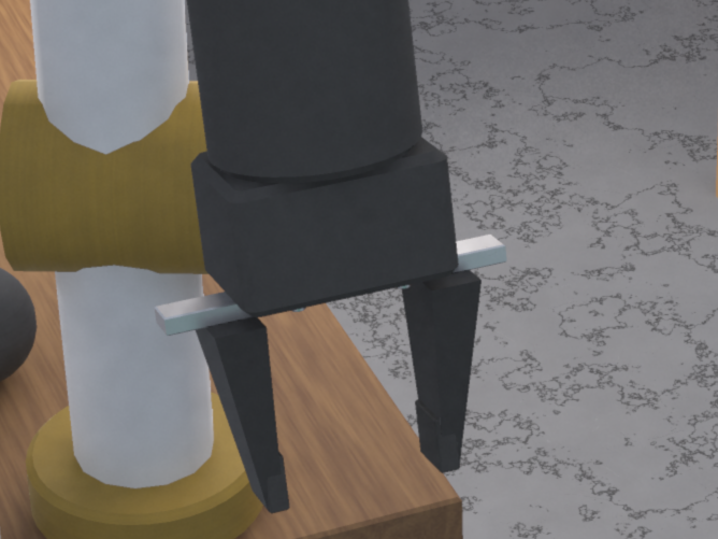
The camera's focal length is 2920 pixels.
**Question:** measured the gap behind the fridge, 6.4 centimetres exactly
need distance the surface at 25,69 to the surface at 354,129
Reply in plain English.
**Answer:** A straight line from the surface at 25,69 to the surface at 354,129 would be 113.6 centimetres long.

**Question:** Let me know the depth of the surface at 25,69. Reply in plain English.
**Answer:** The scene depth at the surface at 25,69 is 197.1 centimetres.

